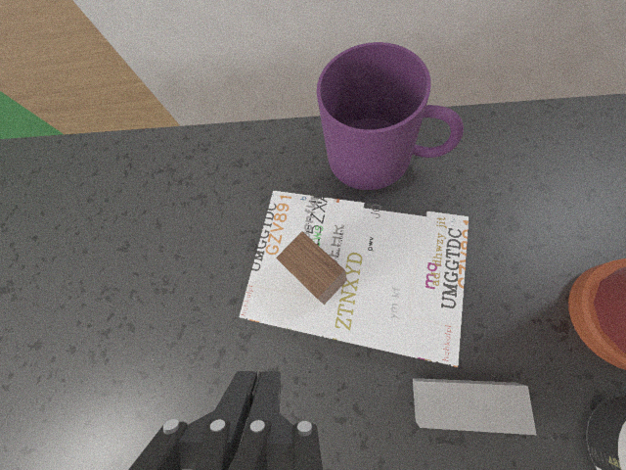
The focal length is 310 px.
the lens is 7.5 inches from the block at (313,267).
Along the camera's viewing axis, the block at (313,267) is 7.5 inches out.
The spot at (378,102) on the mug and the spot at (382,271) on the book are 5.7 inches apart.
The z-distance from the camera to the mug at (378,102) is 10.3 inches.
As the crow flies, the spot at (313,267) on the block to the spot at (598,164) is 9.6 inches.
